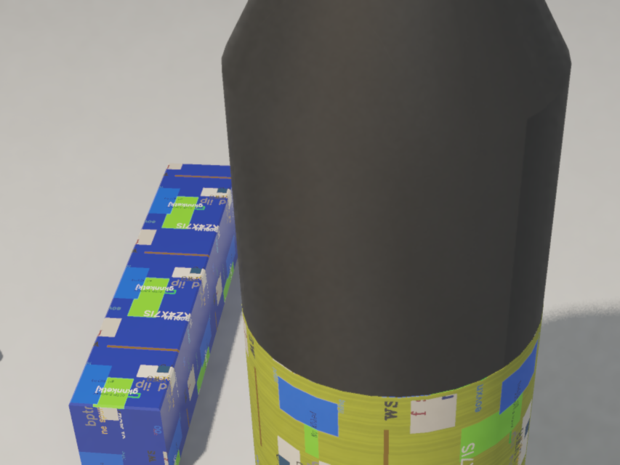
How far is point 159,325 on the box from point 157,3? 442 millimetres.
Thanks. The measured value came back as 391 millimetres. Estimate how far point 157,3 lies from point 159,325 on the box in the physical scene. 391 millimetres.
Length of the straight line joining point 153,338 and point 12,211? 179 millimetres.
